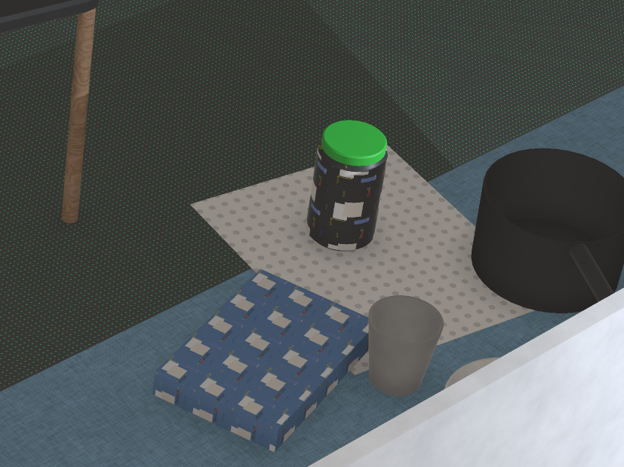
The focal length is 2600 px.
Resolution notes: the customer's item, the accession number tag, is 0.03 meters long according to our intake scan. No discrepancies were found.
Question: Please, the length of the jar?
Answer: Roughly 0.17 meters at its longest.

